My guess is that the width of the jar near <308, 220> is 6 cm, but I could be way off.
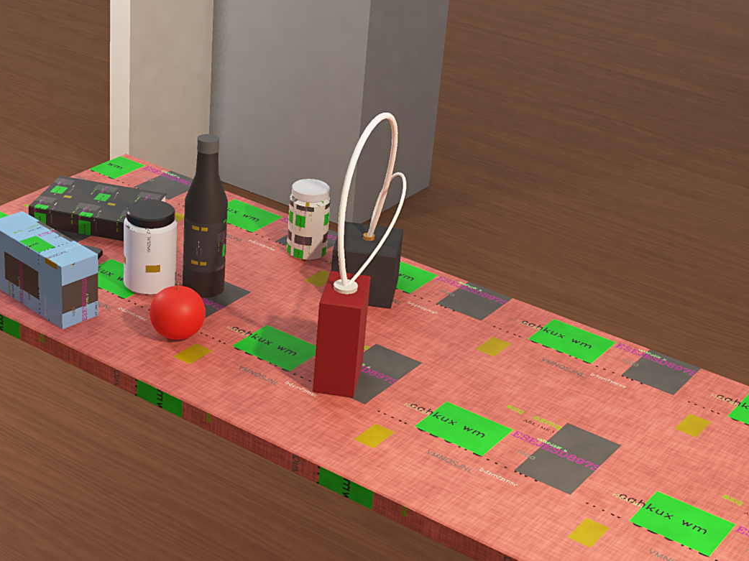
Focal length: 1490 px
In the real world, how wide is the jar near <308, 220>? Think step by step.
Depth ≈ 219.6 cm
Endpoints: (288, 218), (328, 221)
Size in pixels = √((328 - 288)² + (221 - 218)²) = 40 px
Physical size = depth · size in pixels / focal length = 219.6 · 40 / 1490 = 5.9 cm
